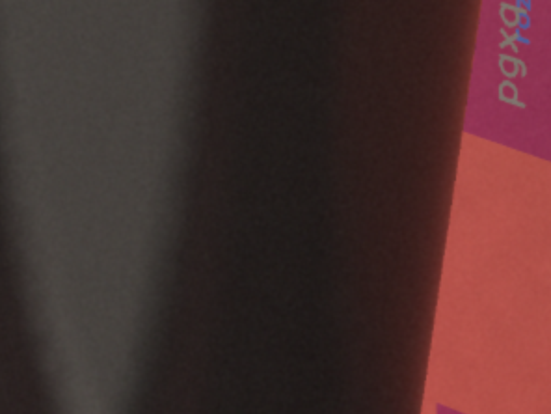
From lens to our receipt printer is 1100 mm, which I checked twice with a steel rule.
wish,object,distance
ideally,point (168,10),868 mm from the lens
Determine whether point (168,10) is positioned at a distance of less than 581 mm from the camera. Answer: Yes.
